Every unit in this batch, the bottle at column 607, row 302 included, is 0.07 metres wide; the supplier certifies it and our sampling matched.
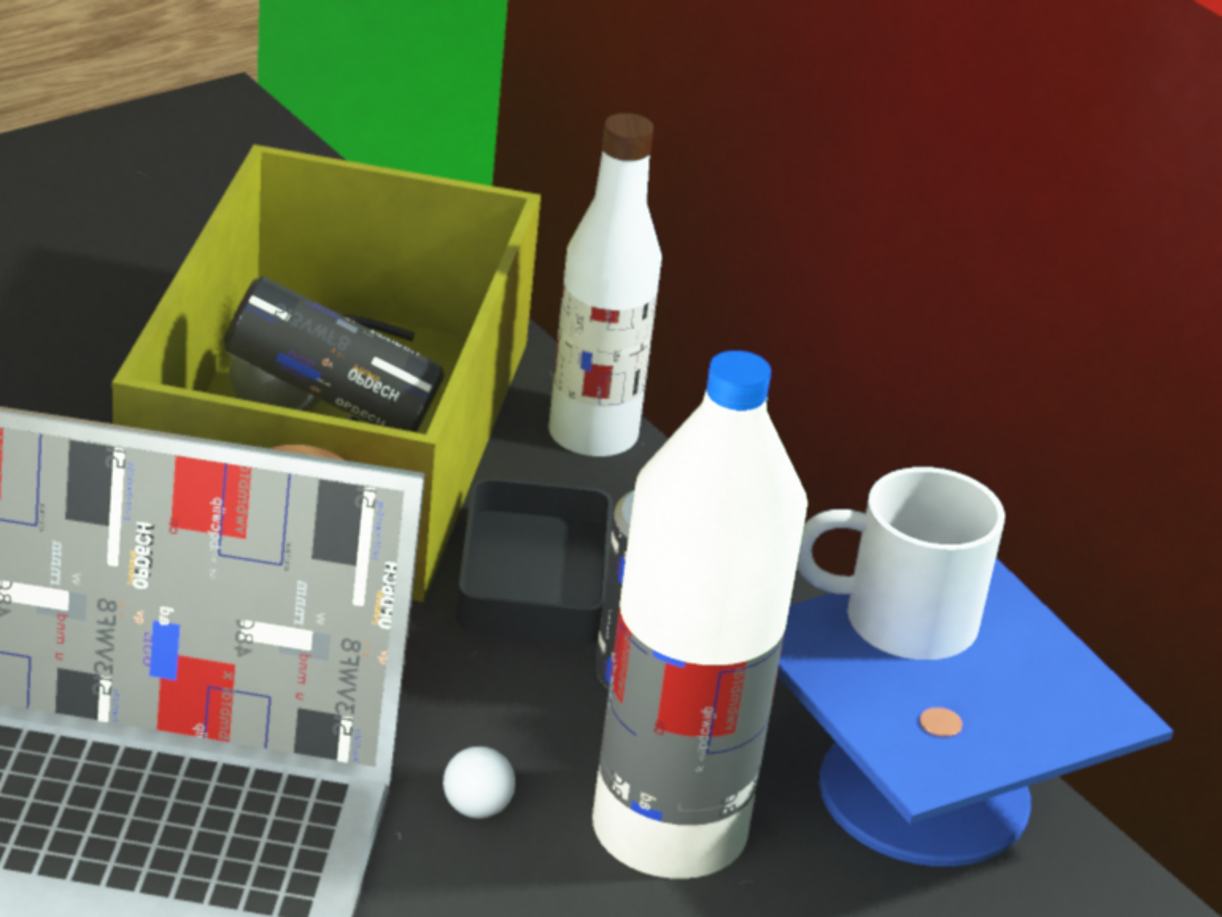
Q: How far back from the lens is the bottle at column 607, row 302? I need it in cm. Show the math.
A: Physical size = 7.0 cm (given)
Edges: (564, 278), (655, 290)
Size in pixels = √((655 - 564)² + (290 - 278)²) = 92 px
Focal length ≈ 2850 px
Depth = focal length × physical size / size in pixels = 2850 × 7.0 / 92 = 216.8 cm
